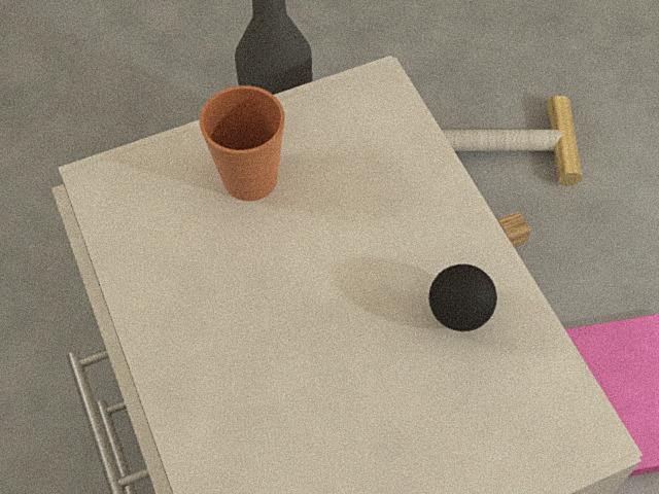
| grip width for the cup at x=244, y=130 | 2.3 in. |
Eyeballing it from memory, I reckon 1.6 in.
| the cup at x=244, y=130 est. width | 2.3 in. |
